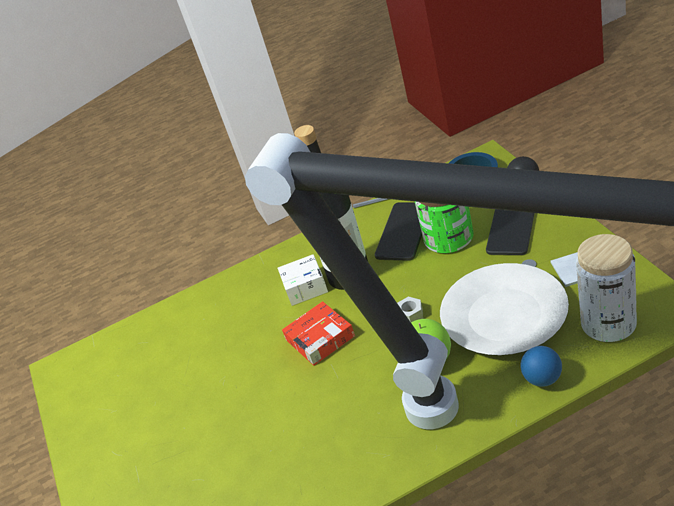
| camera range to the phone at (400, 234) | 154.2 cm. |
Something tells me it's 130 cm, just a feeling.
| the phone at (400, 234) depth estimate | 154.2 cm. |
